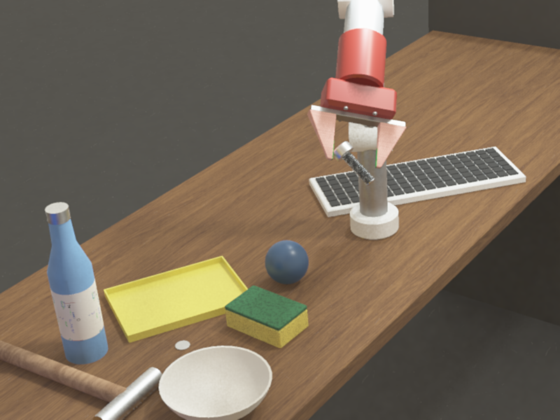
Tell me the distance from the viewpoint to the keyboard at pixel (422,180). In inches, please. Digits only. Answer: 69.4
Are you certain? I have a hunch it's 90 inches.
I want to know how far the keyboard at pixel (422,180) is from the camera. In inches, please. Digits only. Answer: 69.4
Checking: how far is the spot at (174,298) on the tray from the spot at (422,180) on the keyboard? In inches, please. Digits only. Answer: 20.1
